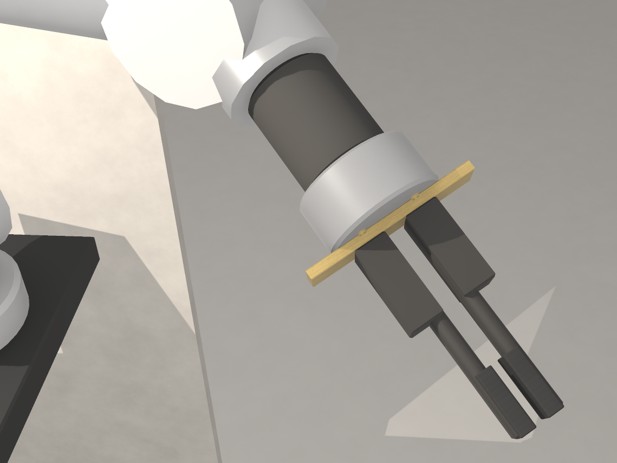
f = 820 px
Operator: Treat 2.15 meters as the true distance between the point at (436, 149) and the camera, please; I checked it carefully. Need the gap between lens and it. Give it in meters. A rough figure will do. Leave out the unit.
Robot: 2.15
